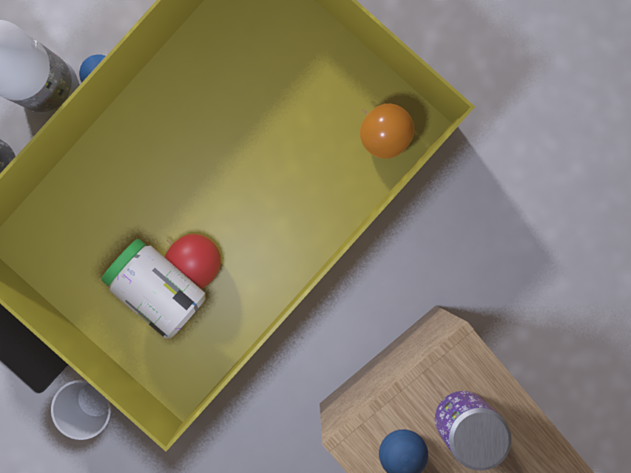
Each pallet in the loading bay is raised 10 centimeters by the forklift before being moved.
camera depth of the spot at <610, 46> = 140.6 centimeters
